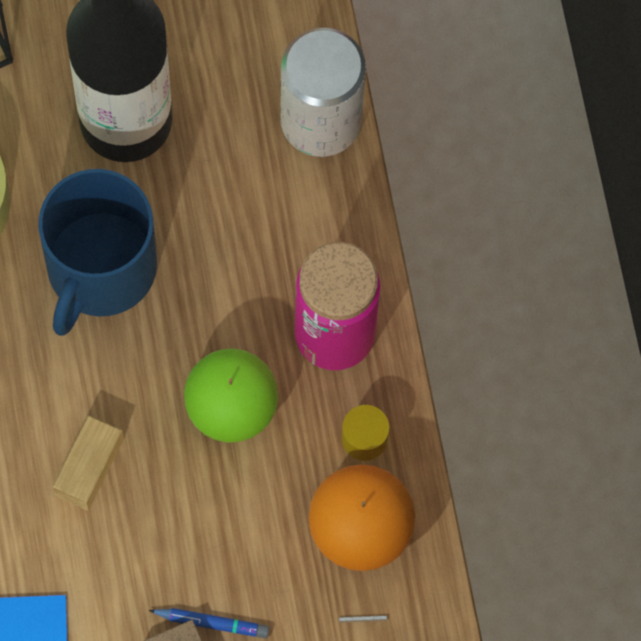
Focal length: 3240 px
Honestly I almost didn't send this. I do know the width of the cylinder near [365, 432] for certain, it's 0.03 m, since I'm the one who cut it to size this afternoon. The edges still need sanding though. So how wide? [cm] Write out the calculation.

True size ≈ 3.0 cm (from the question)
There's nothing to calculate: the width is 3.0 cm.
